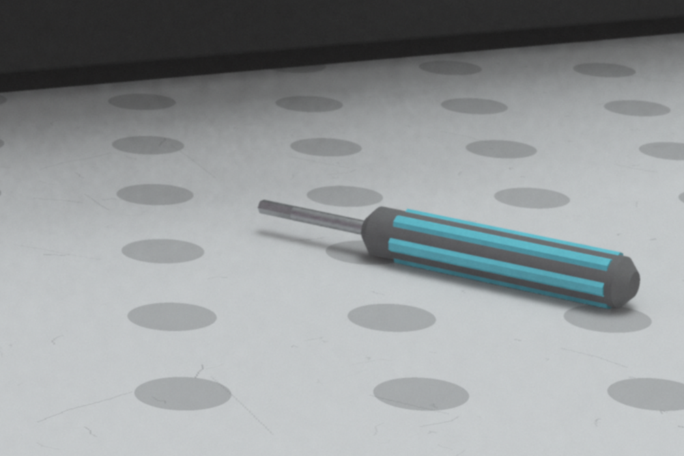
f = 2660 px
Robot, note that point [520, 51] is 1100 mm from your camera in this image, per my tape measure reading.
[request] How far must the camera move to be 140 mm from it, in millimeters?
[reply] 960 mm
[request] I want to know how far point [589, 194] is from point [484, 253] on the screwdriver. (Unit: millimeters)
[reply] 116 mm
